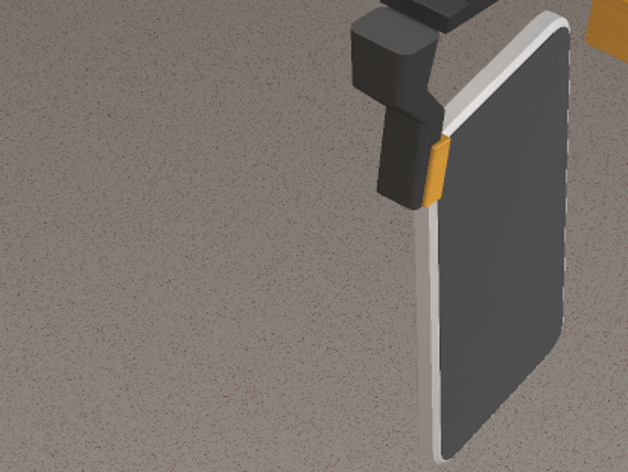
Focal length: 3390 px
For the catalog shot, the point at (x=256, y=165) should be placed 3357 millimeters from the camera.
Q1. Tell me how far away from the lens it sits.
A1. 3273 millimeters

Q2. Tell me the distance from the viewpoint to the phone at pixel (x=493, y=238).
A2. 975 millimeters

